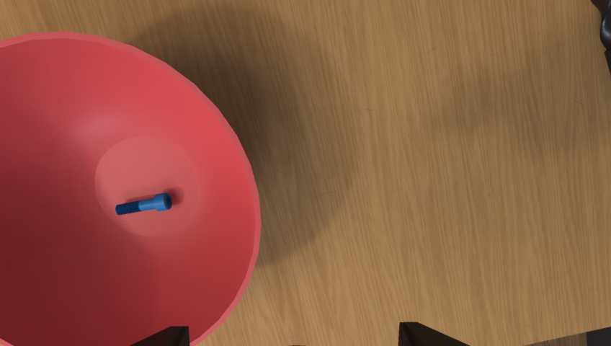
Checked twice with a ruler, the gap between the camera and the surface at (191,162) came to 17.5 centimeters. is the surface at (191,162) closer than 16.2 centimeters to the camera Nope
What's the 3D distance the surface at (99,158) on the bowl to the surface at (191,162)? Around 4.9 centimeters
